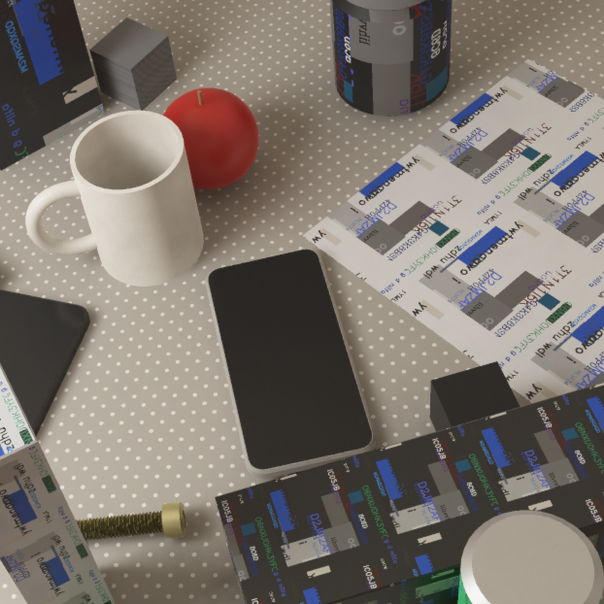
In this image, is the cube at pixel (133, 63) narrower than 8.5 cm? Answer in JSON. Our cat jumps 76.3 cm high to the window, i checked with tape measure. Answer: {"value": true}
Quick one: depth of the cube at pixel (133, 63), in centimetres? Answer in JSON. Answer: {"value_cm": 81.1}
